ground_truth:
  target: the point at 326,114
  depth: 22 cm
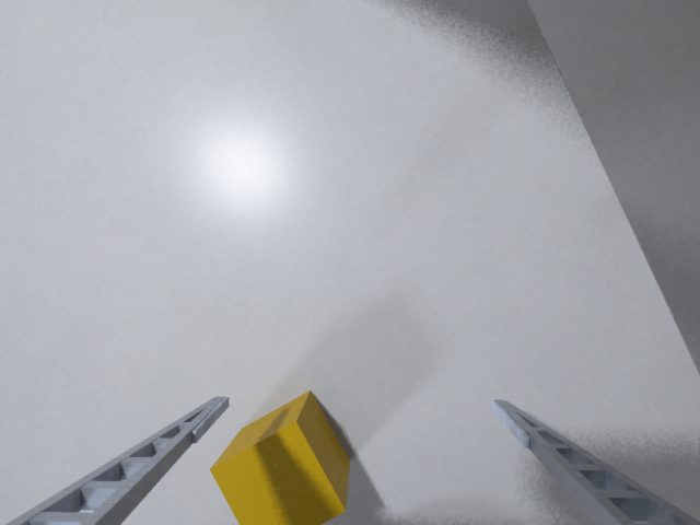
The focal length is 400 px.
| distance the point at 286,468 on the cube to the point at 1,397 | 17.9 cm |
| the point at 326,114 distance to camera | 22 cm |
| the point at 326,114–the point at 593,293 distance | 17.5 cm |
